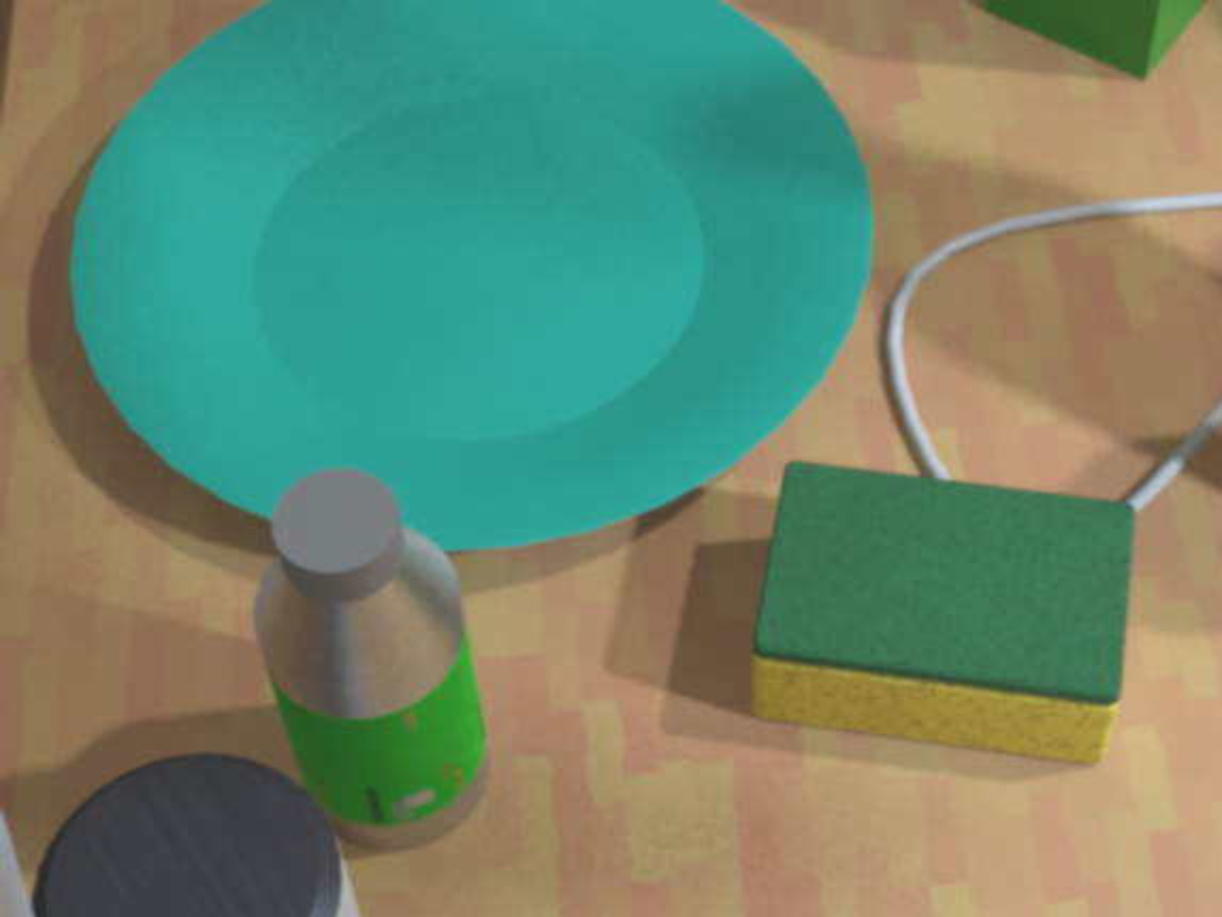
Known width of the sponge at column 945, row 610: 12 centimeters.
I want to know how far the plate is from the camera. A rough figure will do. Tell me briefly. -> The depth of the plate is 92 centimeters.
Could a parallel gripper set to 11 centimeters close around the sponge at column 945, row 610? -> no
